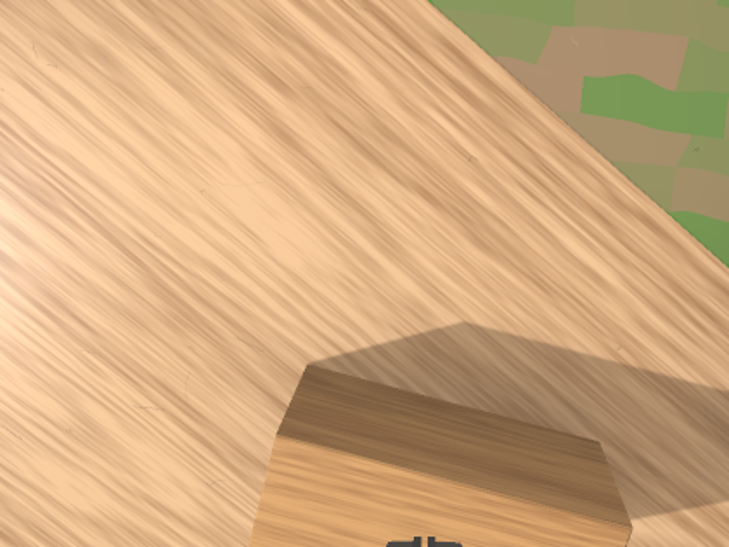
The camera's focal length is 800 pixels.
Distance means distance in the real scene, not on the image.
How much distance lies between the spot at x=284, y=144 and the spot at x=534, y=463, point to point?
111 mm
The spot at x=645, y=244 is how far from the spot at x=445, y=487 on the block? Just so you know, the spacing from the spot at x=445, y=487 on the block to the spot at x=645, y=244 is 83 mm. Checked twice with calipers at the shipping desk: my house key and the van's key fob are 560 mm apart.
83 mm
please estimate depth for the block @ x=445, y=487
188 mm
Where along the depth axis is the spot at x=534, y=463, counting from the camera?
205 mm
